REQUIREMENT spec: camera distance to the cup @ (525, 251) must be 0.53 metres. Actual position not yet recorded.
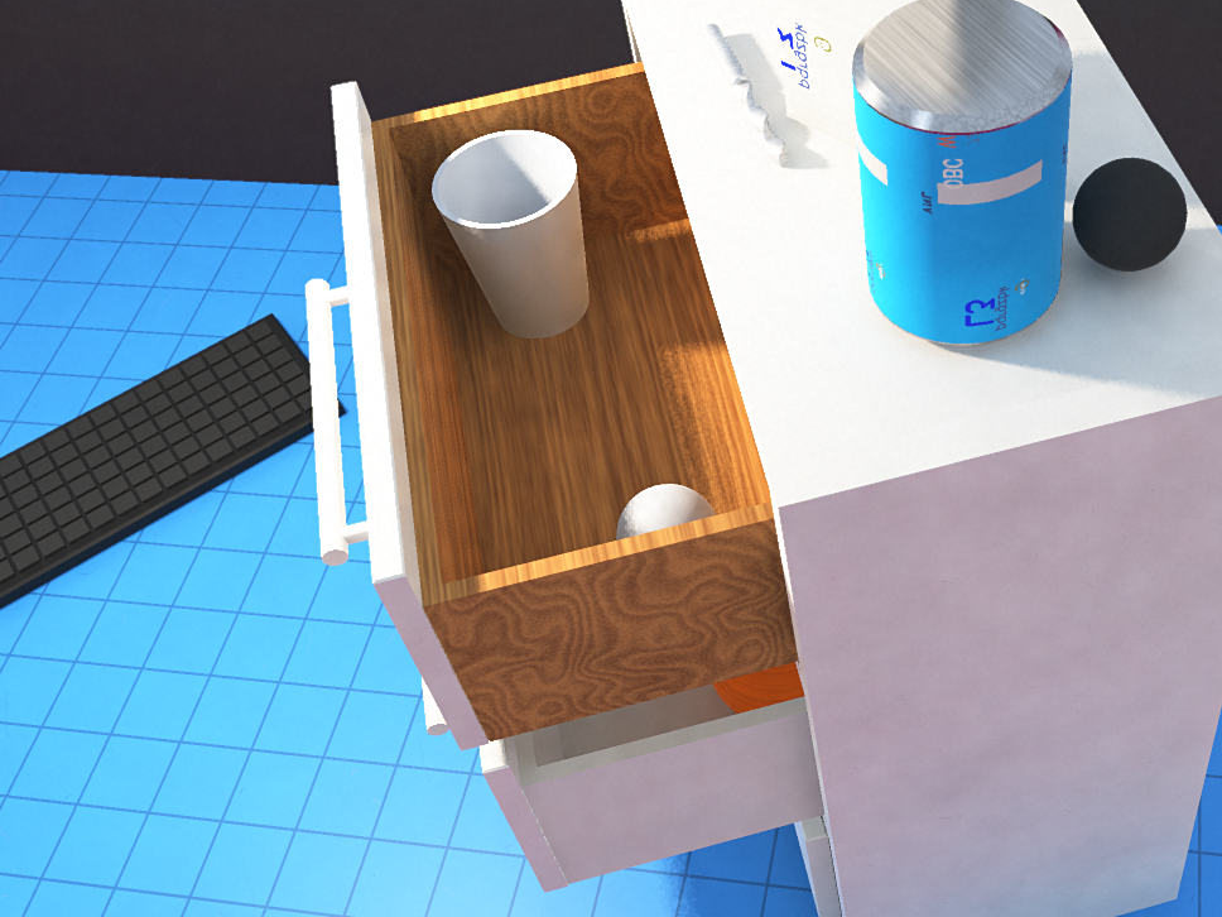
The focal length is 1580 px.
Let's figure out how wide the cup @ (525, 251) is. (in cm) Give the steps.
Distance from the camera ≈ 76.5 cm
Edge pixels: (467, 263), (578, 203)
Span in pixels = √((578 − 467)² + (263 − 203)²) = 126 px
Actual span = distance from the camera × span in pixels ÷ focal length = 76.5 × 126 ÷ 1580 = 6.1 cm
